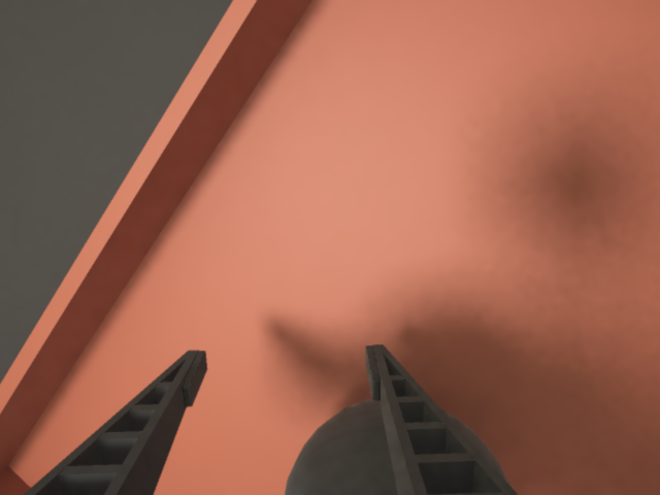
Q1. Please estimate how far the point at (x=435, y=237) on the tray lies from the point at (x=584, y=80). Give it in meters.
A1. About 0.063 m

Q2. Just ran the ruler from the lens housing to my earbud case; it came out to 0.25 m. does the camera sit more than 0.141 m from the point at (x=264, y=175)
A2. Yes

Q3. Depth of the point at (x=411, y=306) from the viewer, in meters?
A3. About 0.162 m

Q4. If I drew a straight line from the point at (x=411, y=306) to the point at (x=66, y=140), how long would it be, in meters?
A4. About 0.149 m

